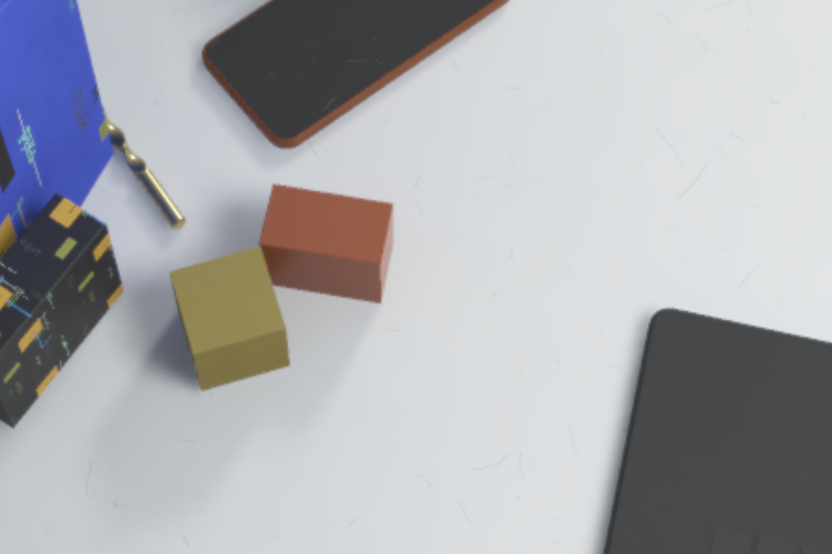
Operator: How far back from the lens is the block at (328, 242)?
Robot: 38 inches
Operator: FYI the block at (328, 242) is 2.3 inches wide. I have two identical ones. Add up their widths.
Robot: 4.6 inches
